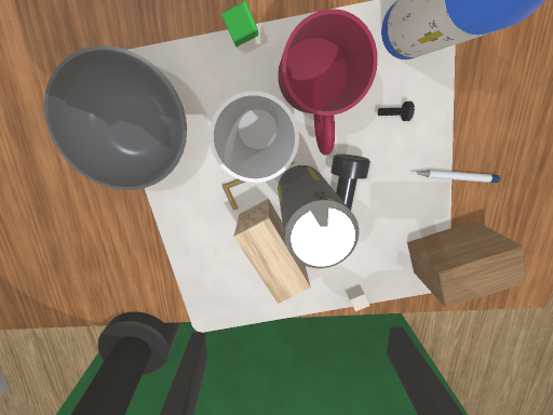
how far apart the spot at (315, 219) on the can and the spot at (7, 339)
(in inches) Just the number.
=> 65.4
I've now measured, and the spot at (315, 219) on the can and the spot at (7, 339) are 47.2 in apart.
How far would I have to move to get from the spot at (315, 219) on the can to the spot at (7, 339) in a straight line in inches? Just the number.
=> 47.2
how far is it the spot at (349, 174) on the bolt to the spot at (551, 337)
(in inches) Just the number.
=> 48.7
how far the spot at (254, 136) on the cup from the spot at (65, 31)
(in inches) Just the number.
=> 5.7
